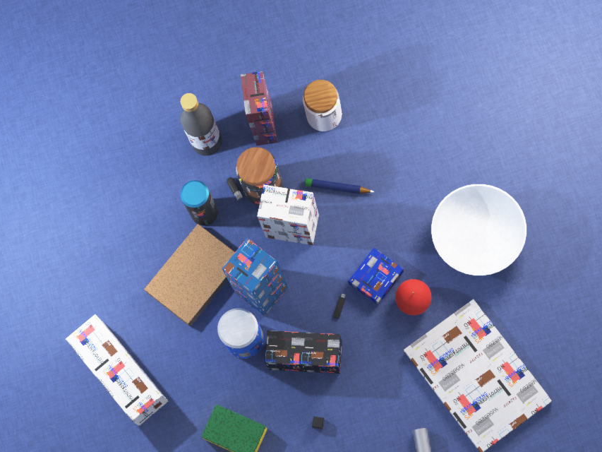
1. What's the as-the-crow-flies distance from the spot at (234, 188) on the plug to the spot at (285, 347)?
0.34 m
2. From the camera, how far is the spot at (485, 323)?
2.83 m
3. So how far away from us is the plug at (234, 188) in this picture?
2.94 m
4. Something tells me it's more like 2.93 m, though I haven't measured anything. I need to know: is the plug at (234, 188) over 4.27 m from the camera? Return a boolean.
false
